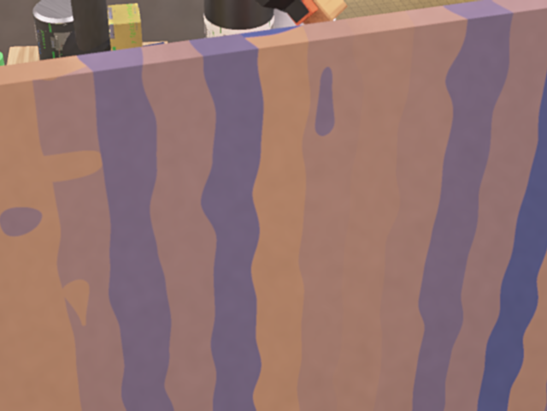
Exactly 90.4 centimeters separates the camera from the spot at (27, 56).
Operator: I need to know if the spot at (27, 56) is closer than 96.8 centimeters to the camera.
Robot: Yes
